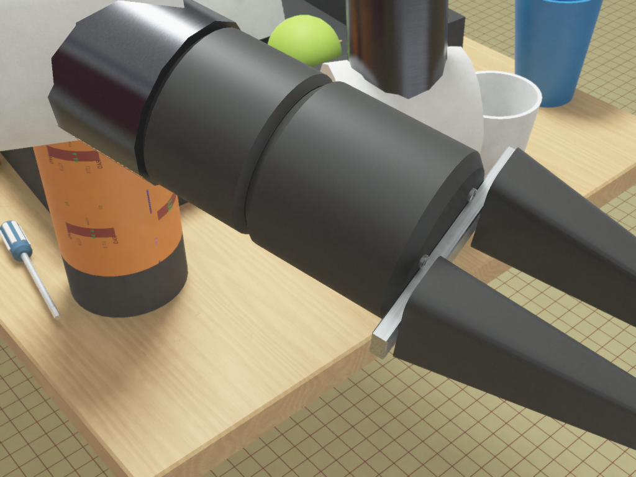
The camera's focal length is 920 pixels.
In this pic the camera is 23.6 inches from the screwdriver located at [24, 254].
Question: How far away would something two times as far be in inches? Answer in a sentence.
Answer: That would be 47.2 inches.

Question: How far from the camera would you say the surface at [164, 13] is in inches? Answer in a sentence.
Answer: The camera is 11.3 inches from the surface at [164, 13].

